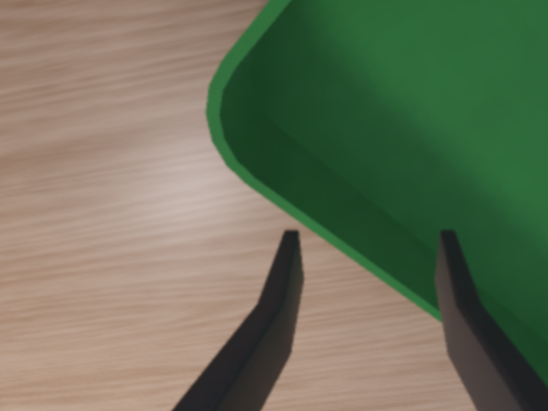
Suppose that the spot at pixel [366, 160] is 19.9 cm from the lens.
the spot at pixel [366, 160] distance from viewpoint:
19.9 cm.
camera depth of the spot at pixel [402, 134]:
18.8 cm.
